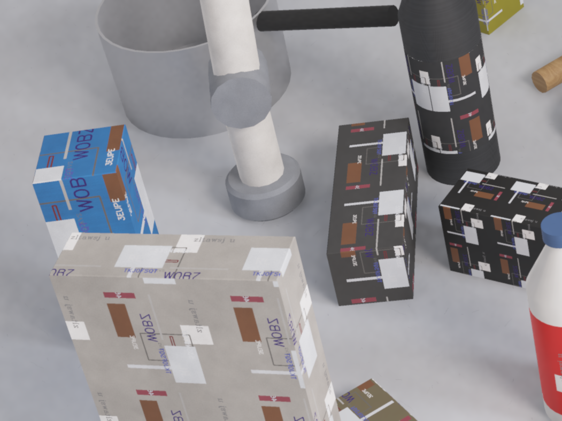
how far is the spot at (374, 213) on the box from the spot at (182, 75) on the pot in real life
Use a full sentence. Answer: The vector from the spot at (182, 75) on the pot to the spot at (374, 213) on the box has a length of 0.33 m.
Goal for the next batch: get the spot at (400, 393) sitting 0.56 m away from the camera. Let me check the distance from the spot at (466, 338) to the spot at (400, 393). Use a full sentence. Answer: The 3D distance between the spot at (466, 338) and the spot at (400, 393) comes to 0.09 m.
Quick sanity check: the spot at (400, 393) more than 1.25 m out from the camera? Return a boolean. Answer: true
